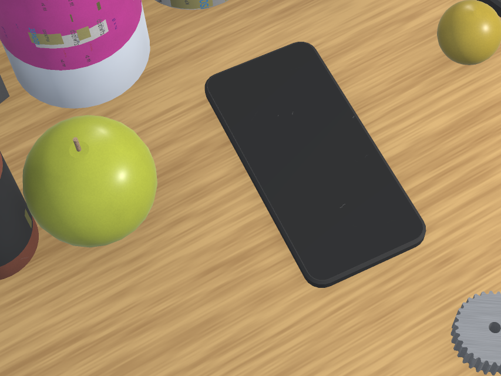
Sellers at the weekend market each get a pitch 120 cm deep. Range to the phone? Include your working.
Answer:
Actual size ≈ 7.6 cm
Edge pixels: (258, 191), (367, 132)
Size in the image = √((367 − 258)² + (191 − 132)²) = 124 px
Focal length ≈ 980 px
Depth = focal length × actual size ÷ size in the image = 980 × 7.6 ÷ 124 = 60.1 cm
